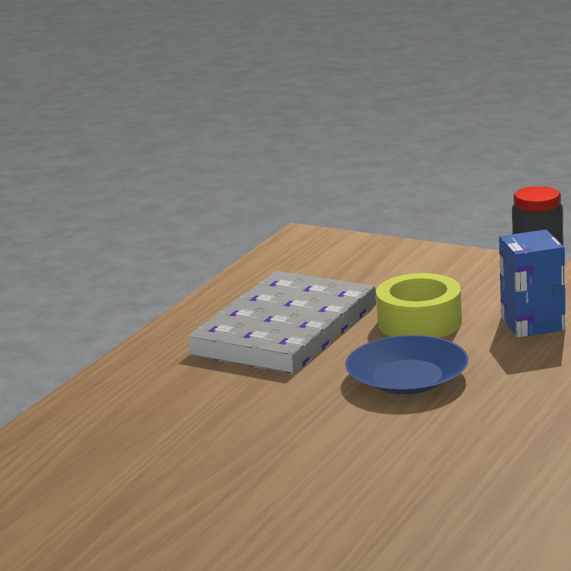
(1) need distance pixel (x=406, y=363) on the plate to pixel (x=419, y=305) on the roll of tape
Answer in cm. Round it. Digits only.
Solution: 9
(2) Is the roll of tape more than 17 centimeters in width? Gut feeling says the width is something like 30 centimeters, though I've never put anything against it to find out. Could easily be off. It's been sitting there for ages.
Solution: nope
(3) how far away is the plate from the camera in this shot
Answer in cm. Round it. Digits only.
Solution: 210
